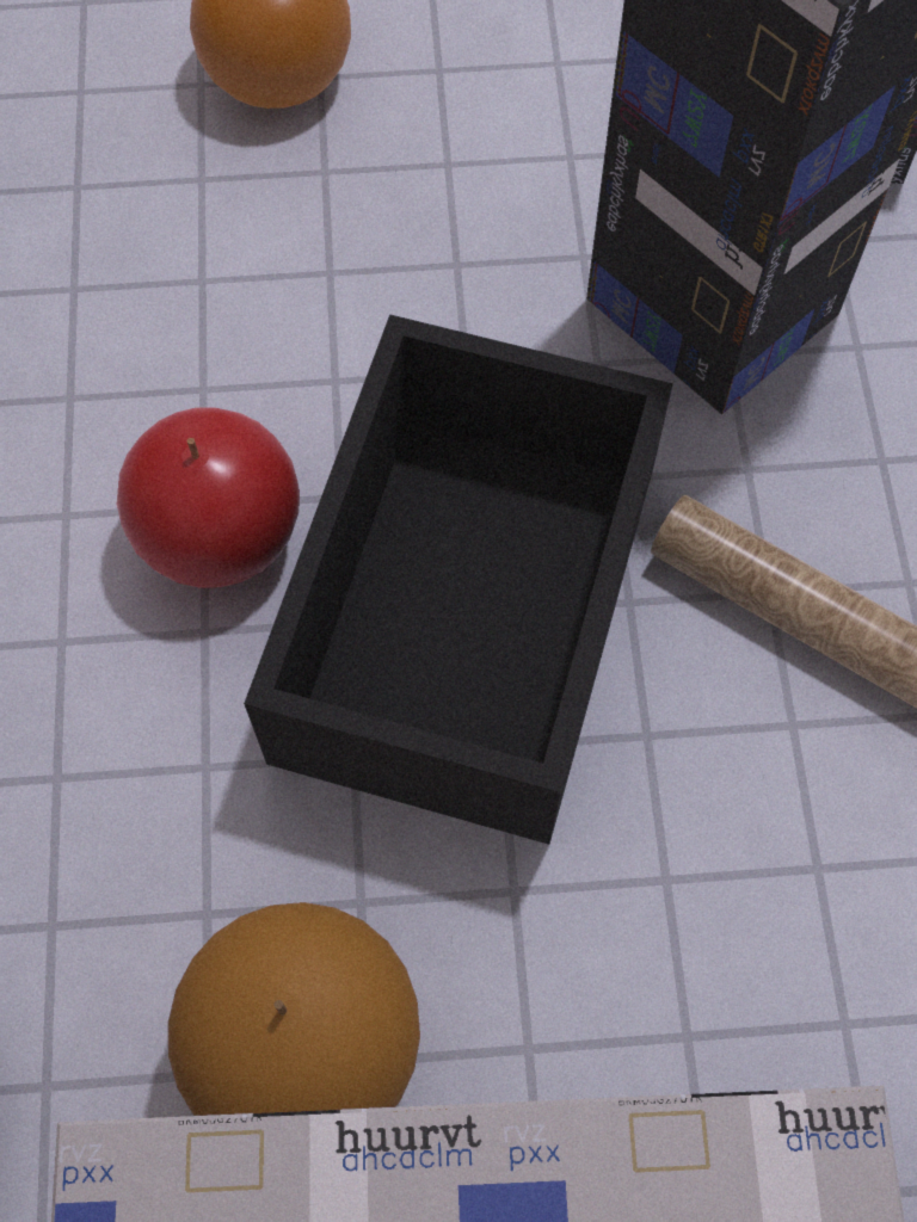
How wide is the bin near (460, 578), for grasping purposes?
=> approx. 0.104 m
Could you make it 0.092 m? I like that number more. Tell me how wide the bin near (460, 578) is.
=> approx. 0.104 m
